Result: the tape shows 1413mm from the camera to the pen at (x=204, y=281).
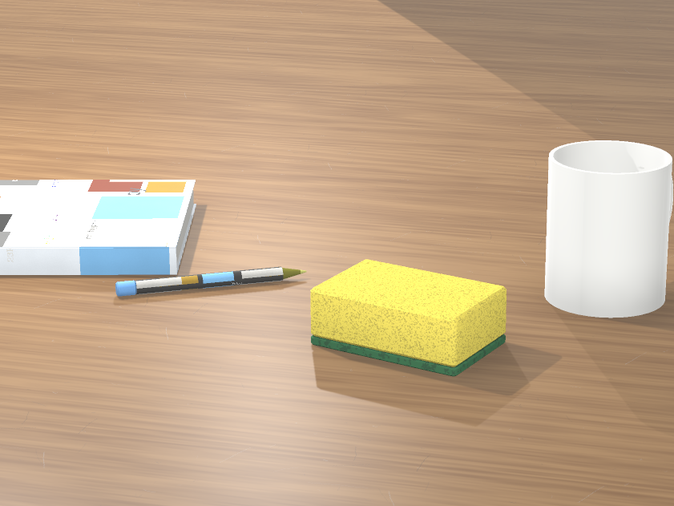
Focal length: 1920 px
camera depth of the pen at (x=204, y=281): 1413mm
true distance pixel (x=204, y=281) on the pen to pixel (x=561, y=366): 289mm
